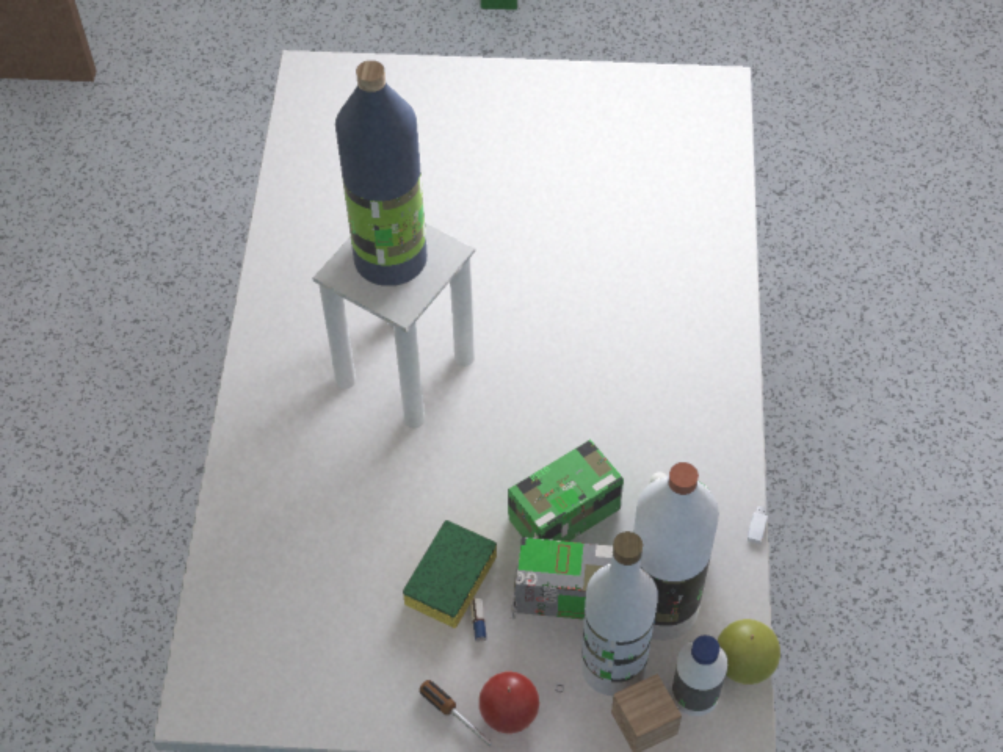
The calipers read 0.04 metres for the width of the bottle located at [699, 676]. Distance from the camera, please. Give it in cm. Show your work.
Actual span ≈ 4.0 cm (your figure)
Endpoints: (675, 670), (723, 680)
Apparent span = √((723 − 675)² + (680 − 670)²) = 49 px
Focal length ≈ 1600 px
Depth = focal length × actual span ÷ apparent span = 1600 × 4.0 ÷ 49 = 130.6 cm
